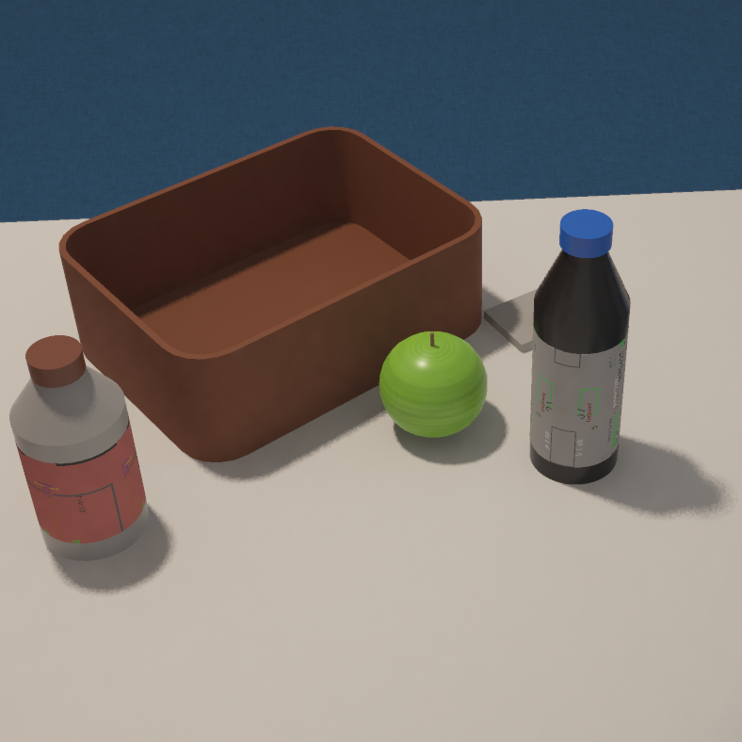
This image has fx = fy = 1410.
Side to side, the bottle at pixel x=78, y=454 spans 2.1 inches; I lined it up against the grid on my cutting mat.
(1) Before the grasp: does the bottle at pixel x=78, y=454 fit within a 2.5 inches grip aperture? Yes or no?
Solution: Yes.
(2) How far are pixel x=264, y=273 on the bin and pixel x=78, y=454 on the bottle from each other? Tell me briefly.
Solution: Between pixel x=264, y=273 on the bin and pixel x=78, y=454 on the bottle, the distance is 10.3 inches.
